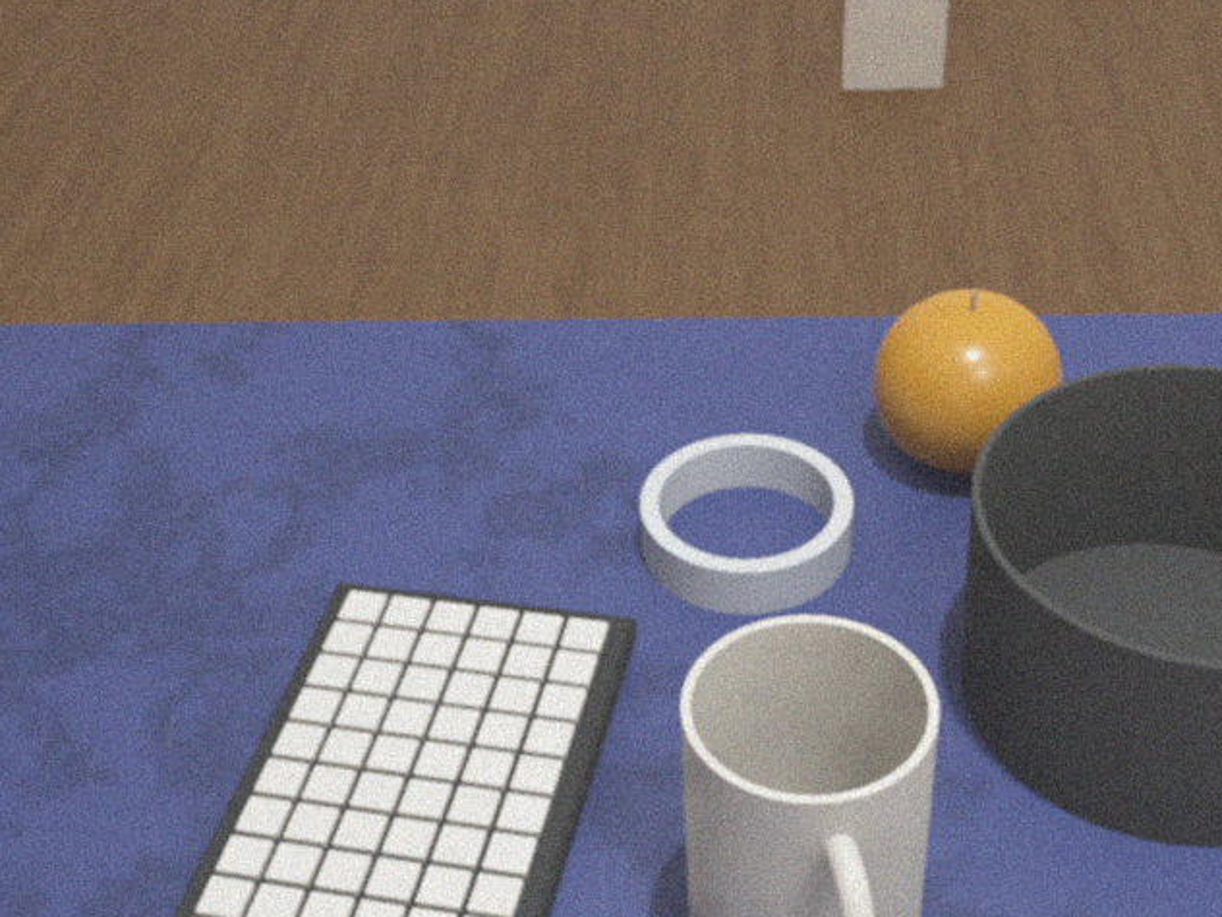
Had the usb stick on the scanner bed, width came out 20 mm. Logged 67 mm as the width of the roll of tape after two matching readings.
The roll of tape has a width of 67 mm.
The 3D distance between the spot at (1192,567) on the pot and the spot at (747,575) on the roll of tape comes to 144 mm.
